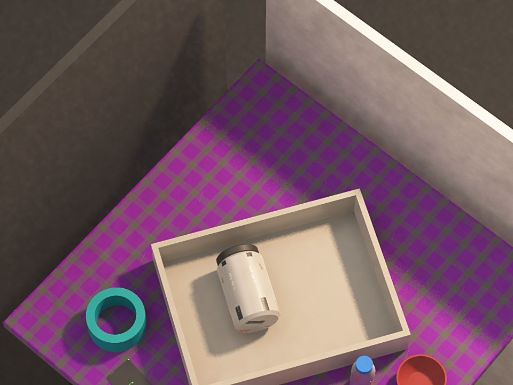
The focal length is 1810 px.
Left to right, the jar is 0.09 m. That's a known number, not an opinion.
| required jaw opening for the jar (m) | 0.09 |
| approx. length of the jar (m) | 0.17 |
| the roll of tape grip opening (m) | 0.11 |
